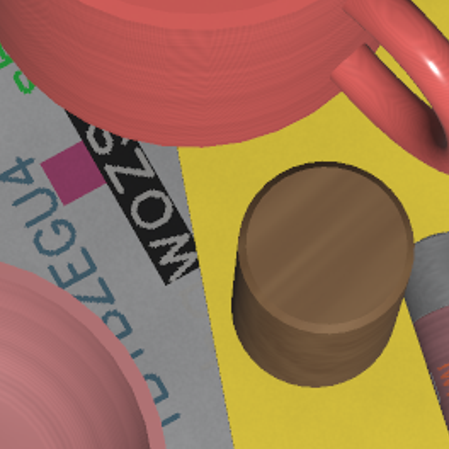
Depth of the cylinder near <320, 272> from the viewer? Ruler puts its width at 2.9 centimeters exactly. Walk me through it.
Real span = 2.9 cm (from the question)
Edge pixels: (237, 253), (404, 295)
Span in the image = √((404 − 237)² + (295 − 253)²) = 172 px
Focal length ≈ 4090 px
Depth = focal length × real span ÷ span in the image = 4090 × 2.9 ÷ 172 = 69.0 cm
